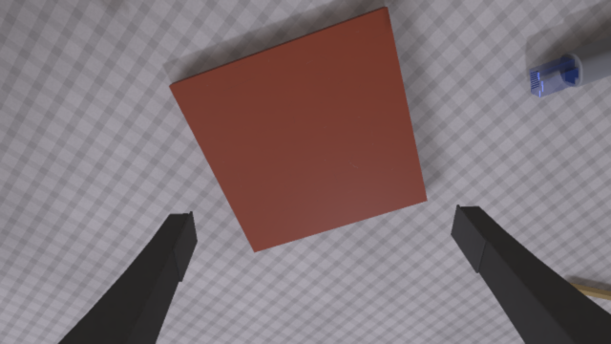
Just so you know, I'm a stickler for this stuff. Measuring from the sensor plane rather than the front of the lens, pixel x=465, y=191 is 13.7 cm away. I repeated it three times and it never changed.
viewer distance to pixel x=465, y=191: 13.7 cm
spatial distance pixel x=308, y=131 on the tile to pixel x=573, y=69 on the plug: 8.2 cm
